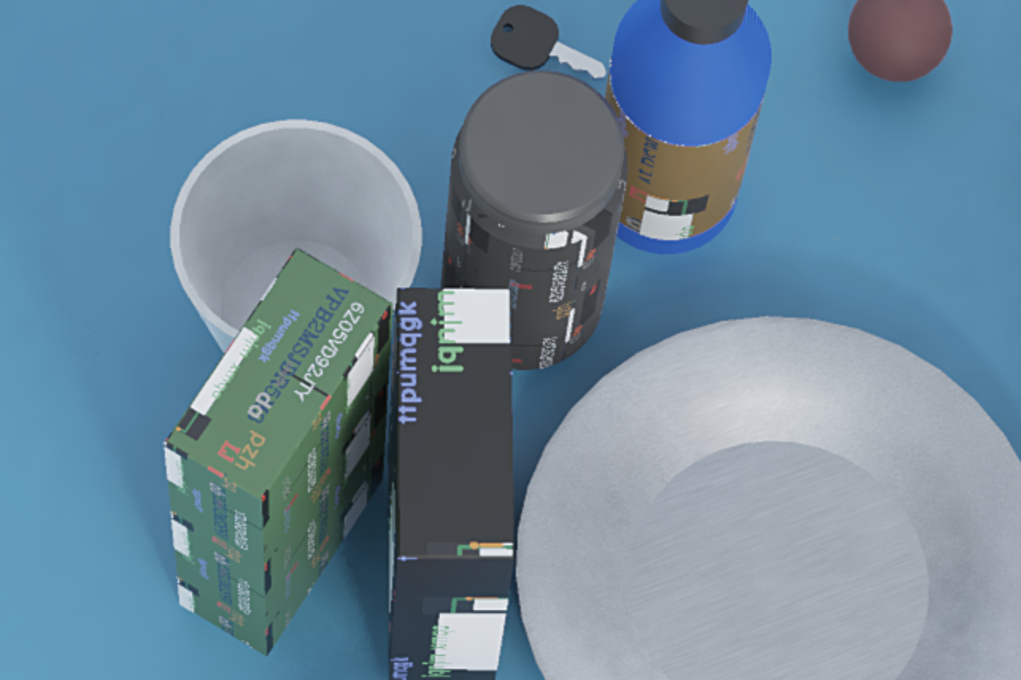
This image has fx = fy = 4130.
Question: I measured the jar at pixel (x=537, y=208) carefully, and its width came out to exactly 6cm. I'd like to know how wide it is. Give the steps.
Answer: Actual size = 6.0 cm (given)
No estimate is needed, so the answer is 6.0 cm.
